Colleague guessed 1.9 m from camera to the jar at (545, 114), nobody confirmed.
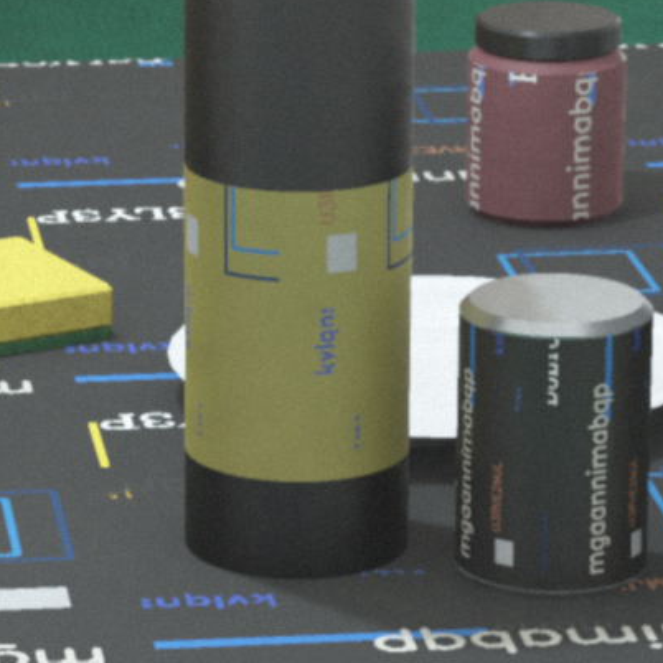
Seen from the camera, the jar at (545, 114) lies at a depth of 2.2 m.
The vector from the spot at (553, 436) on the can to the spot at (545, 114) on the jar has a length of 0.5 m.
